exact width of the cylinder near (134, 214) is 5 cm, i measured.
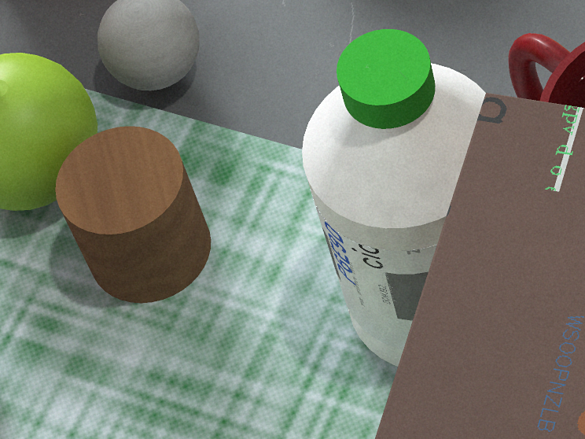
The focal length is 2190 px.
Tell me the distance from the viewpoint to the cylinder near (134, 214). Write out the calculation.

Real size = 5.0 cm, as given
Edge pixels: (75, 238), (193, 191)
Apparent size = √((193 - 75)² + (238 - 191)²) = 127 px
Distance from the camera = focal length · real size / apparent size = 2190 · 5.0 / 127 = 86.2 cm
